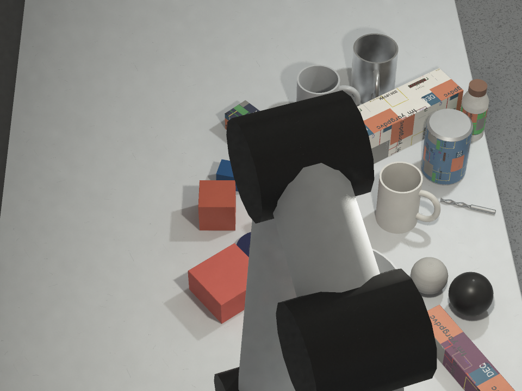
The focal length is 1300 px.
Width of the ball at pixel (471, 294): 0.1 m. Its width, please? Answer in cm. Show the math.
Real span ≈ 10.0 cm (your figure)
So the width is 10.0 cm.
